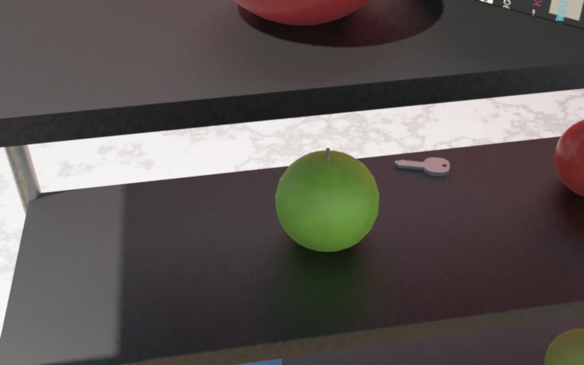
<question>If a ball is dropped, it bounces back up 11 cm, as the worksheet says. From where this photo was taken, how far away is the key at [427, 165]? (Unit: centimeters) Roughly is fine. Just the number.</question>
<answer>56</answer>
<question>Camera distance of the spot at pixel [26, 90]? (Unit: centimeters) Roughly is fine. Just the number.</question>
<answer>33</answer>
